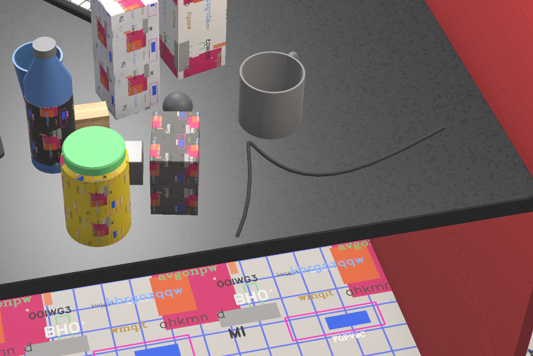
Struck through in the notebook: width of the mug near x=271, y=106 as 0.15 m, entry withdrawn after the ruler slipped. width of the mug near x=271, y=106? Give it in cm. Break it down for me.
Distance from the camera ~ 174.2 cm
Endpoints: (239, 94), (303, 96)
Size in the image = sqrt((303 - 239)**2 + (96 - 94)**2) = 64 px
Focal length ~ 1270 px
Actual size = distance from the camera * size in the image / focal length = 174.2 * 64 / 1270 = 8.8 cm
